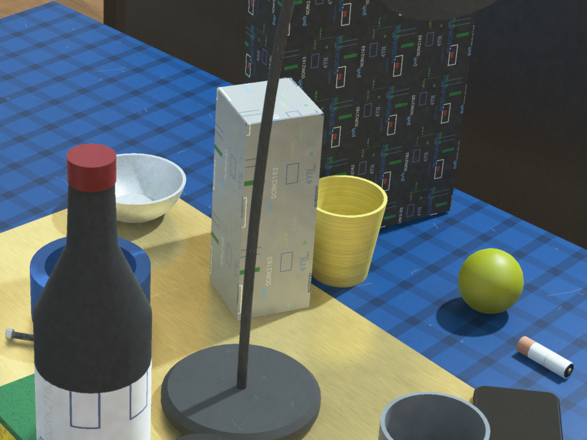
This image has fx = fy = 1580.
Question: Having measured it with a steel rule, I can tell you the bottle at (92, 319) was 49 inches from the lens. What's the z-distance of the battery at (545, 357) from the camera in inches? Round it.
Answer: roughly 65 inches

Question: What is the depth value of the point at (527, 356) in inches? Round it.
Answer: roughly 66 inches

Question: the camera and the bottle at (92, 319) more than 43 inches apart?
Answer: yes

